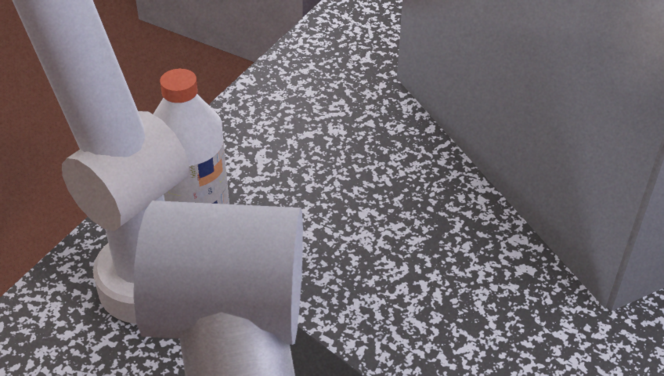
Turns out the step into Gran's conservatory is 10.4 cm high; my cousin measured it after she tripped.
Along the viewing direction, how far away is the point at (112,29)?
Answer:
Approximately 261.5 cm.
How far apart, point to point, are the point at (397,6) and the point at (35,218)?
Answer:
Approximately 121.4 cm.
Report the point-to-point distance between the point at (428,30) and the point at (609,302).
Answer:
Approximately 32.8 cm.
